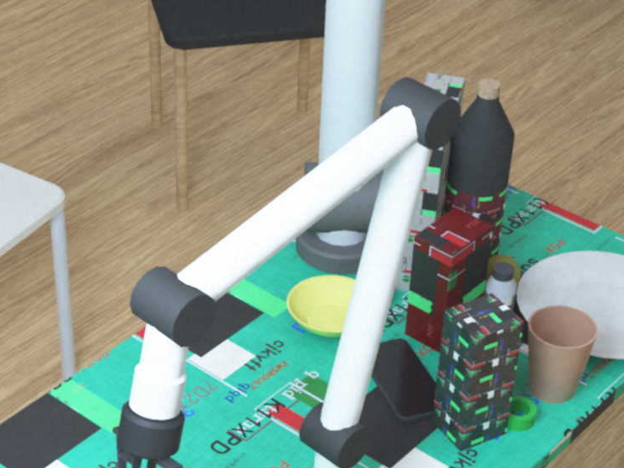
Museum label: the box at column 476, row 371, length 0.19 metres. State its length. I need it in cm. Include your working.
Real size = 19.0 cm (as stated)
There's nothing to calculate: the length is 19.0 cm.
